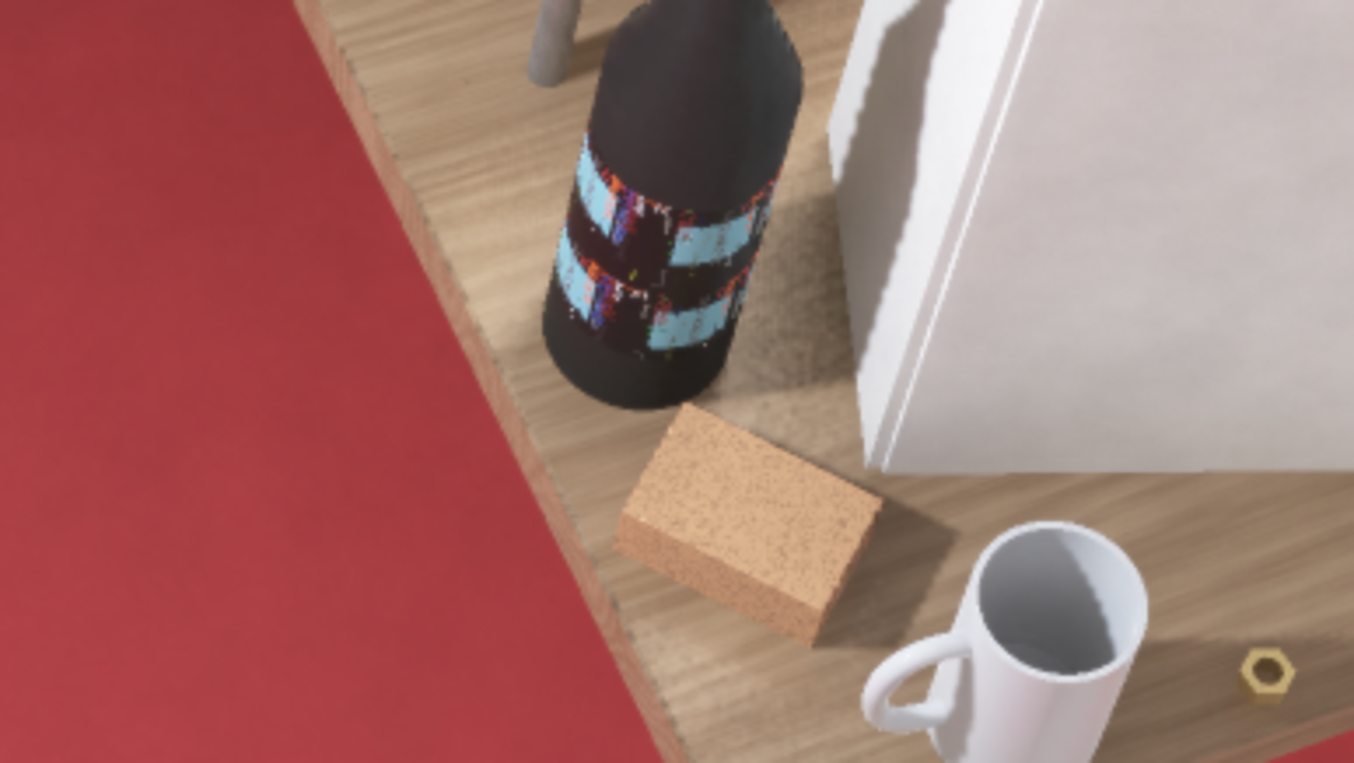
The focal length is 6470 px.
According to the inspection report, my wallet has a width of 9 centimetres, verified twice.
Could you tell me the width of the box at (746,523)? 6 centimetres
